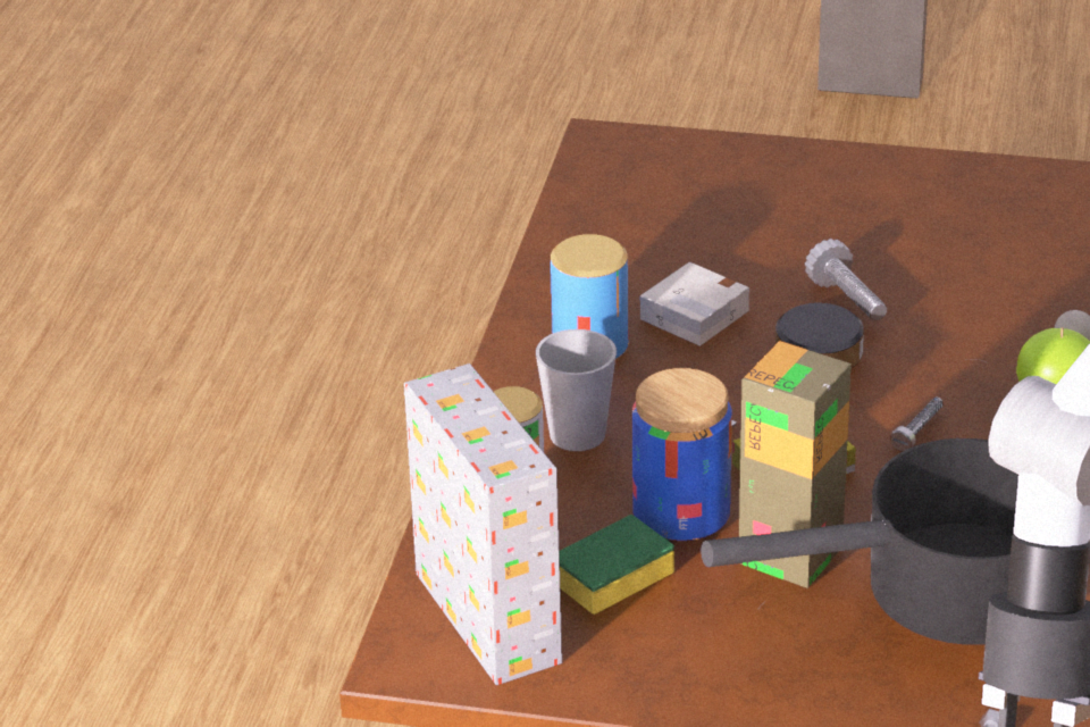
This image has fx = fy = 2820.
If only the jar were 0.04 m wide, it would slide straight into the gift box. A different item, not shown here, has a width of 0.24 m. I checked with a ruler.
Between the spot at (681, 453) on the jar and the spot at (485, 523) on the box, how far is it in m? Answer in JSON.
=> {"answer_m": 0.25}
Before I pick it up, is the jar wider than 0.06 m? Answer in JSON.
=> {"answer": true}
